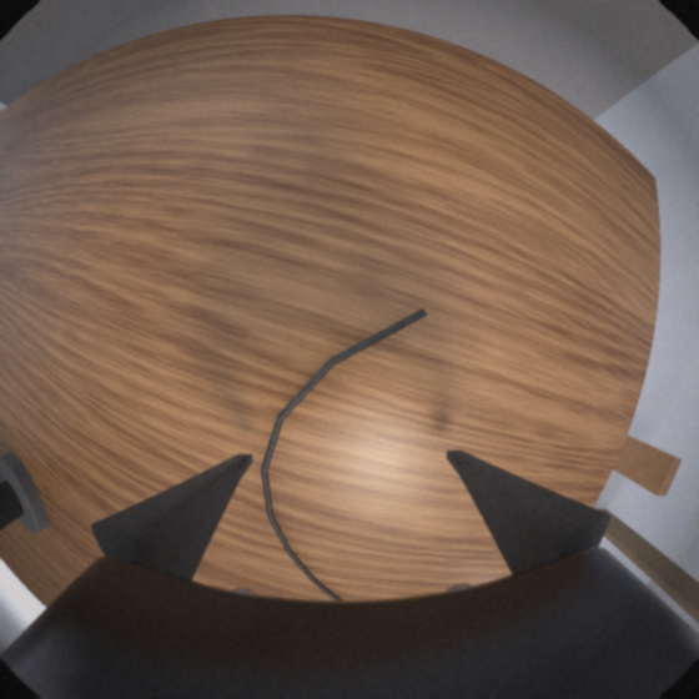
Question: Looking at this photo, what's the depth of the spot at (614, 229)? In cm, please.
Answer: Around 12 centimetres.

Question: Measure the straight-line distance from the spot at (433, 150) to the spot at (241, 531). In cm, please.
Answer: My estimate is 23 centimetres.

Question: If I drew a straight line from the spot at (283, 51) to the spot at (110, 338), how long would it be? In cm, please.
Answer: Looks like 21 centimetres.

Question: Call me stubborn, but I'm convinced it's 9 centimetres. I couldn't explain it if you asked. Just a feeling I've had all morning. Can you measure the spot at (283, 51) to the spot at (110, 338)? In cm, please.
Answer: 21 centimetres

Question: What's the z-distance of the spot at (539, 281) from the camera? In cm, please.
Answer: The depth is 12 centimetres.

